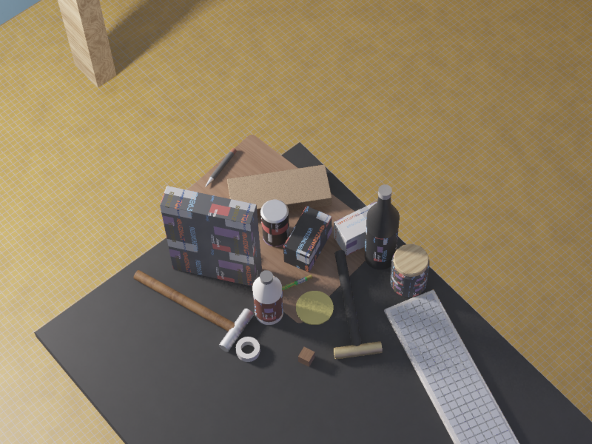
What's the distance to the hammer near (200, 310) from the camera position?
3.05 m
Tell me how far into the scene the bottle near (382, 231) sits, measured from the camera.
2.97 m
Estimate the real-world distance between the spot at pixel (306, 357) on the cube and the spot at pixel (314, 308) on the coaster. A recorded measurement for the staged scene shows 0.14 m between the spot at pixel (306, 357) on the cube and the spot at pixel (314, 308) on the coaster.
0.14 m
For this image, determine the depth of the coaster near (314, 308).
3.05 m
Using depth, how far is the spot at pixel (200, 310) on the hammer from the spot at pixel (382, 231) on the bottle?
0.47 m
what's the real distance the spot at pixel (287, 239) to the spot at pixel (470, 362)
0.51 m
